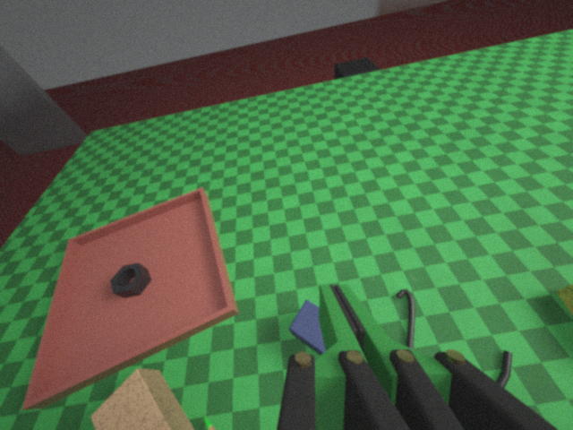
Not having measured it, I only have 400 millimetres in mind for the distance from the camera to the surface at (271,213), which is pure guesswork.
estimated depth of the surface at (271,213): 352 millimetres
